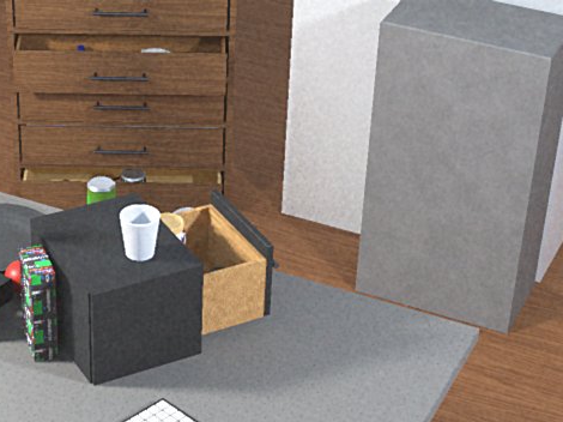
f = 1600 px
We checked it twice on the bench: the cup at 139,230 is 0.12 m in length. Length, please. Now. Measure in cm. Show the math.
True size ≈ 12.0 cm (given)
Answer: 12.0 cm
